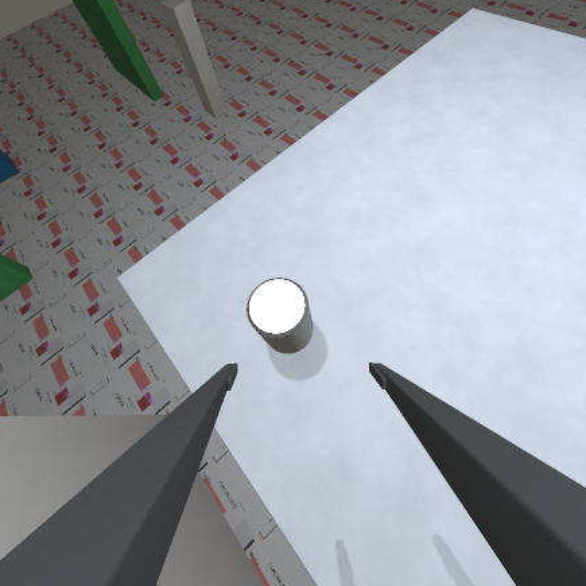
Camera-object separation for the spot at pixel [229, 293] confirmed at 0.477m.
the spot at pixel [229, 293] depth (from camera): 0.477m
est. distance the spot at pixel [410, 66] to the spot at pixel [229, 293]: 0.662m
